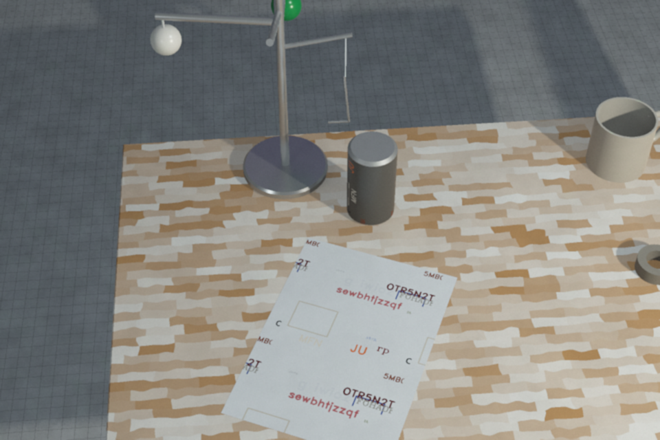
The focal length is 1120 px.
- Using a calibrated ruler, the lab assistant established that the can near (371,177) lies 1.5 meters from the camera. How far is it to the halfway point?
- 0.75 meters
